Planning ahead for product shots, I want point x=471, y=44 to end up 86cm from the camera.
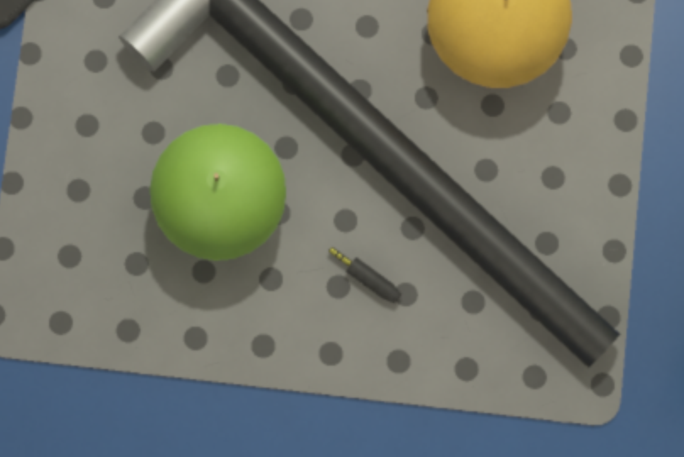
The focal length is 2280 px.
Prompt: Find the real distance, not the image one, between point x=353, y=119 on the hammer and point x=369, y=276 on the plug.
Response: 8.4cm.

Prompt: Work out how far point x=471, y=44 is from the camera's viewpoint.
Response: 117.8cm.

